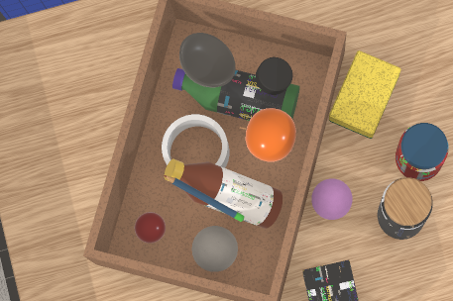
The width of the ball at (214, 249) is 6 cm.
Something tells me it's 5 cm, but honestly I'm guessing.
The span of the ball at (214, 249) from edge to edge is 6 cm.
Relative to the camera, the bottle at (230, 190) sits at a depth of 192 cm.
